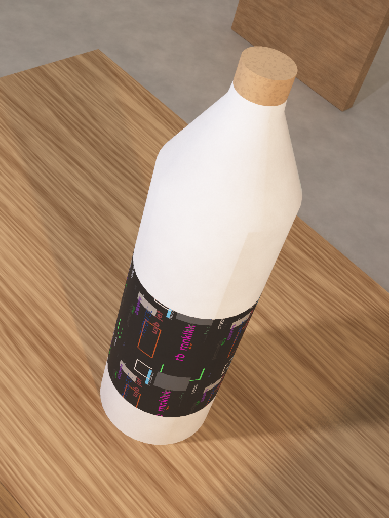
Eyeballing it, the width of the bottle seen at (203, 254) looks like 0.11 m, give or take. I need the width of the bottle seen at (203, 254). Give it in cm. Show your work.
Distance from the camera ≈ 46.4 cm
Endpoints: (142, 216), (270, 273)
Size in pixels = √((270 - 142)² + (273 - 216)²) = 140 px
Focal length ≈ 770 px
Actual size = distance from the camera · size in pixels / focal length = 46.4 · 140 / 770 = 8.4 cm
